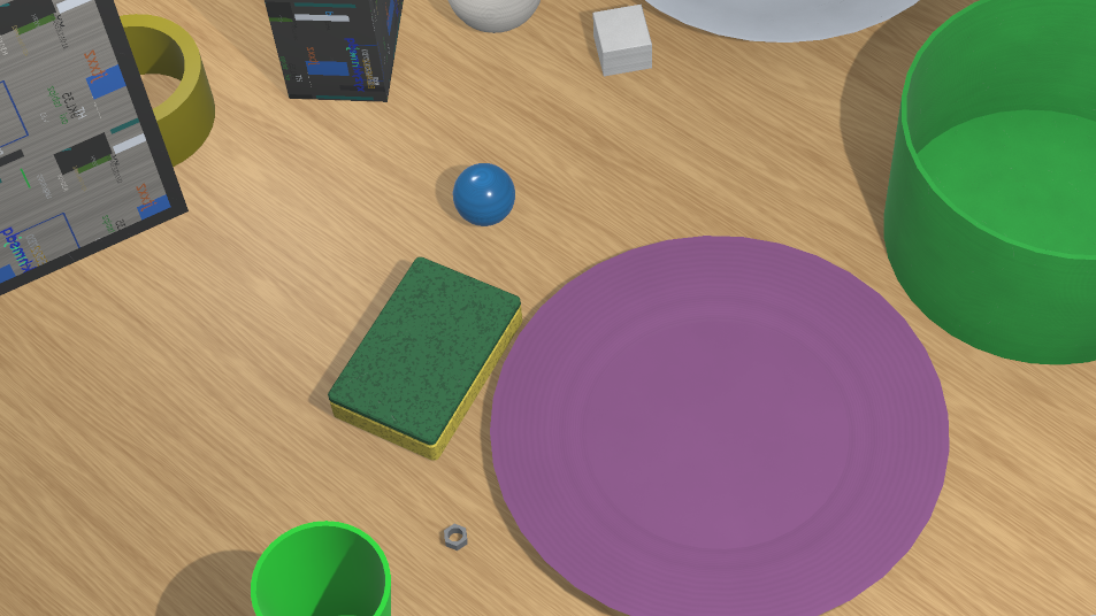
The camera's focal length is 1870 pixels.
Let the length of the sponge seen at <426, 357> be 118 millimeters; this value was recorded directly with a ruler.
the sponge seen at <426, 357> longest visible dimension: 118 millimeters
